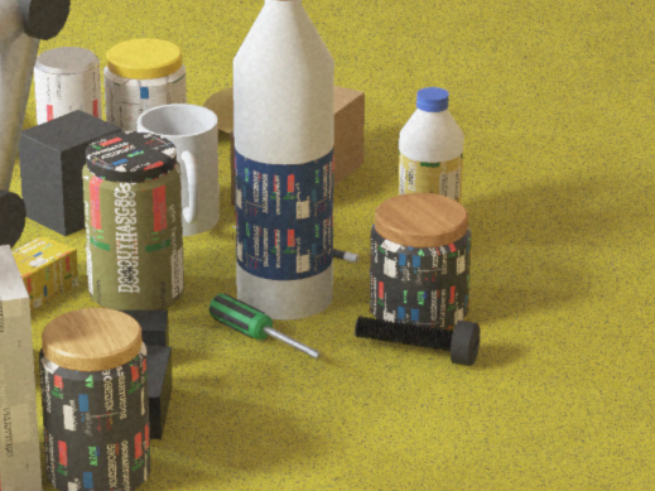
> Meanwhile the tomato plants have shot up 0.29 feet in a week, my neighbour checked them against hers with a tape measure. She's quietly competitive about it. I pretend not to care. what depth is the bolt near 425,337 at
6.4 feet
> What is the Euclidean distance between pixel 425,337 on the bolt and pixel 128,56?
1.7 feet
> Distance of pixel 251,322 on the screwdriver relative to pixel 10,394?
1 foot
